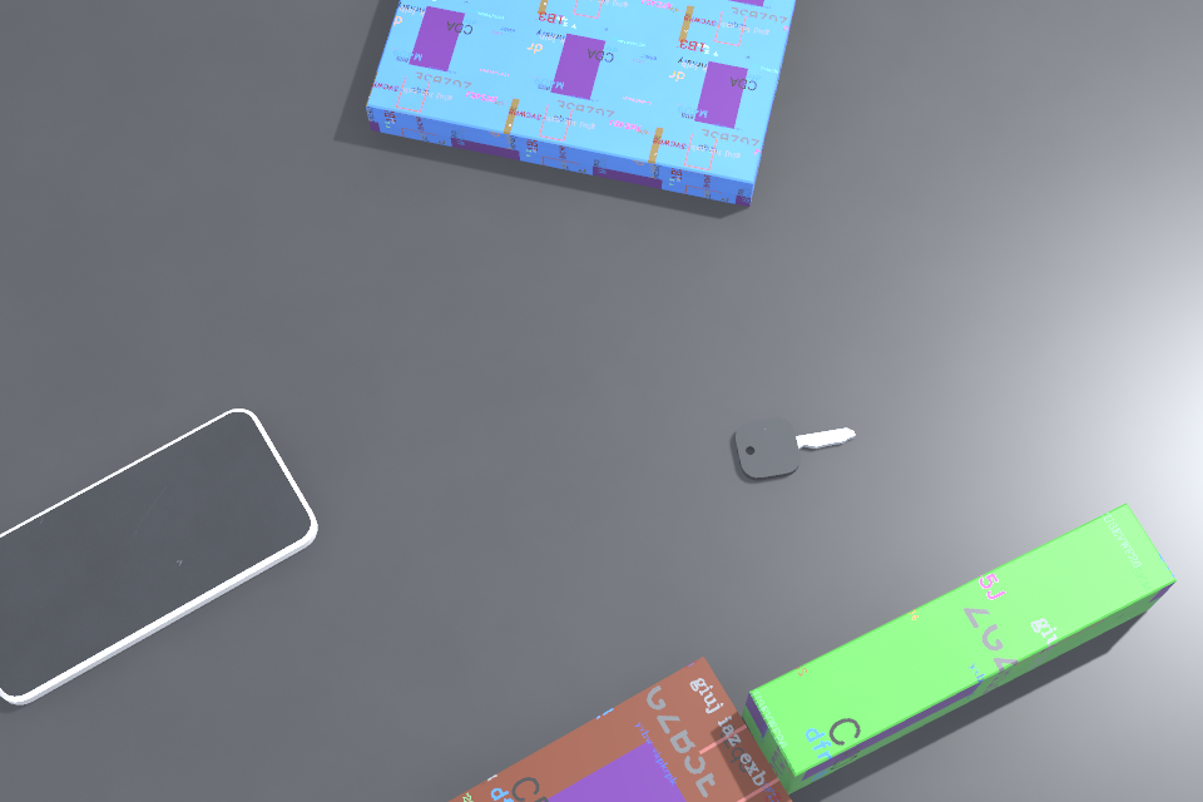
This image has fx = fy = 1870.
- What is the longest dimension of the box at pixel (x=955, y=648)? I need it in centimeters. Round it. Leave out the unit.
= 18
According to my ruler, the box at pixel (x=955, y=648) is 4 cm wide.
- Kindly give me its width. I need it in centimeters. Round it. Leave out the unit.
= 4
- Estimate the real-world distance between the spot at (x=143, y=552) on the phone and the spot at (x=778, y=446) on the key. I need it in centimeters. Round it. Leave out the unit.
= 26
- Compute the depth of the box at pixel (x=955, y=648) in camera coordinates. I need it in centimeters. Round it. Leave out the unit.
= 69
